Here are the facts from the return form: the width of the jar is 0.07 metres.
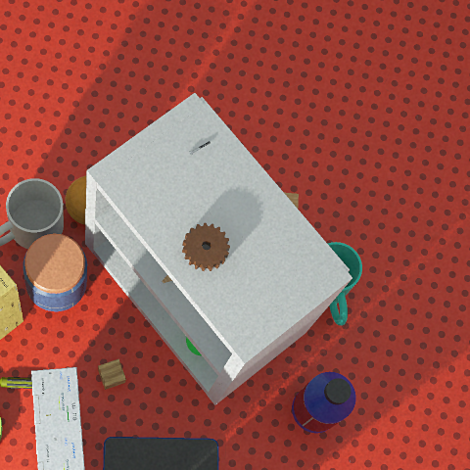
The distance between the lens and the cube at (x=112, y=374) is 1.4 metres.
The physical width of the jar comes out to 0.07 metres.
